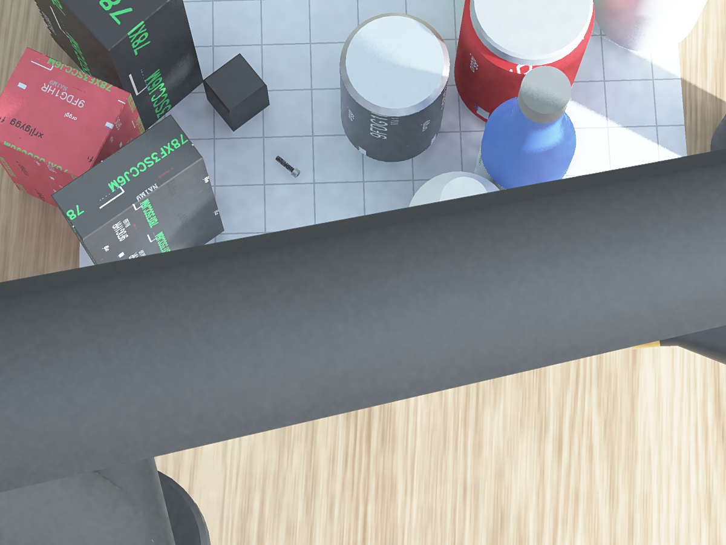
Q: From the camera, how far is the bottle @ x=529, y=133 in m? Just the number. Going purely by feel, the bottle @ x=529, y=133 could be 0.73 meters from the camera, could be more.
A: 1.014
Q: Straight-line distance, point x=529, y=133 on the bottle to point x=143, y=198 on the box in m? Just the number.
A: 0.241
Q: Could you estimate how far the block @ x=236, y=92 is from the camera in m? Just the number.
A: 1.177
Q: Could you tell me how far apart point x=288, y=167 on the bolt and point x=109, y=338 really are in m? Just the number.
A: 0.677
